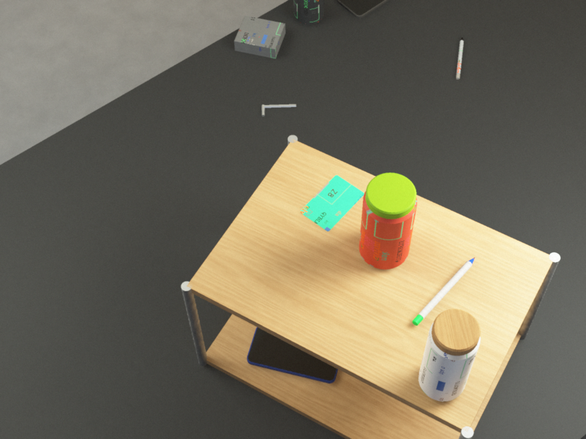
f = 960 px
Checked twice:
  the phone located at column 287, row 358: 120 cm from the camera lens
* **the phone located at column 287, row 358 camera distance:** 120 cm
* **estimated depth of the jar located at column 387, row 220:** 97 cm
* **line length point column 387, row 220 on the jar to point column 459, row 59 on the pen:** 58 cm
